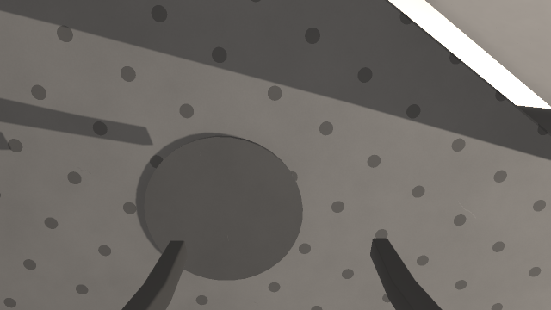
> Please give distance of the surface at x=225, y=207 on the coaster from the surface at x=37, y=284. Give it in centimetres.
15
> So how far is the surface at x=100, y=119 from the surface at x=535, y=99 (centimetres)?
115.8
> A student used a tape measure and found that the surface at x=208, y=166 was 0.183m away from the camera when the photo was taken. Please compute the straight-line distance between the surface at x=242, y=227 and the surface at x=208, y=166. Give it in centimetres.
5
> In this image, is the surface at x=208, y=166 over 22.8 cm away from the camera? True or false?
False
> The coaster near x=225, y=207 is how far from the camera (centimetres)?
19.1
